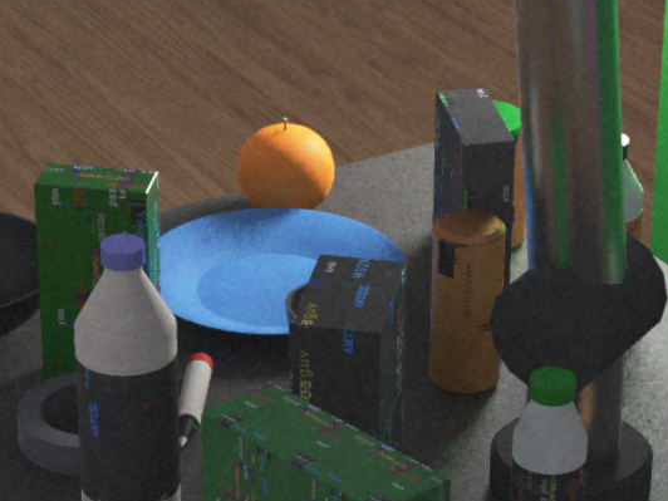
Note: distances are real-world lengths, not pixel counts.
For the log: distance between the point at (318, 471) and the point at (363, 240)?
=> 65 cm.
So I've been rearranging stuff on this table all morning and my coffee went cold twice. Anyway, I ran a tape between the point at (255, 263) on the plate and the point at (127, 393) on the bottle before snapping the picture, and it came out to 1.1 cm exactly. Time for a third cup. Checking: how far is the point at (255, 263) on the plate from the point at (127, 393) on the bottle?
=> Roughly 41 cm. The 1.1 cm figure must have the wrong number or unit.
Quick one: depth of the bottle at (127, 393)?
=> 196 cm.
